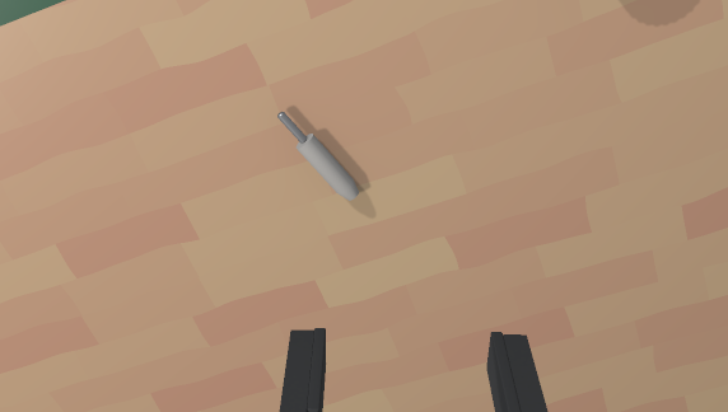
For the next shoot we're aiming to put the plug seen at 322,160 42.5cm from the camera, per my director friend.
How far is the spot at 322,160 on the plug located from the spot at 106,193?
Approx. 11.3cm

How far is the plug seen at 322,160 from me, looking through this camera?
Approx. 37.3cm

